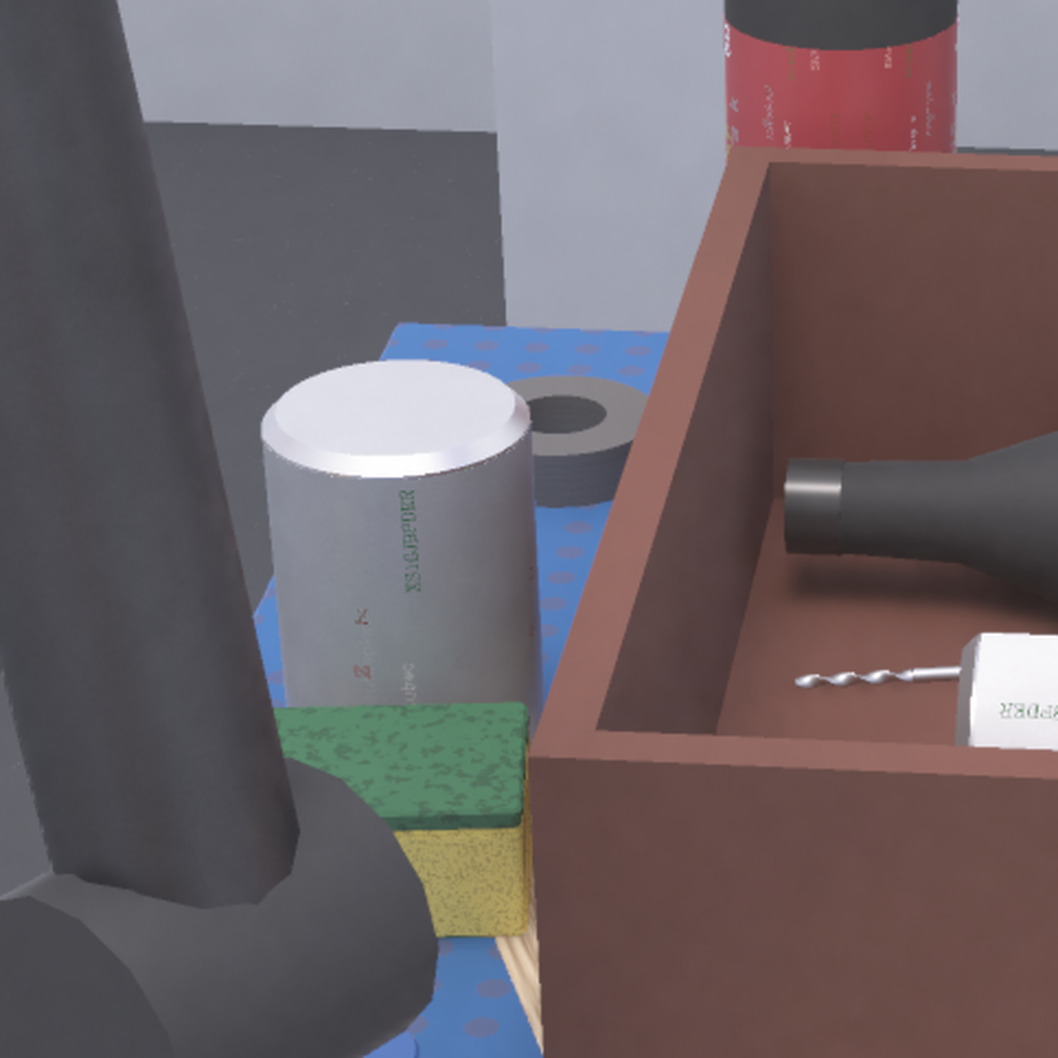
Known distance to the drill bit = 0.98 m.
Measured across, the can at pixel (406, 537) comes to 0.06 m.
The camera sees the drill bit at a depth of 0.98 m.
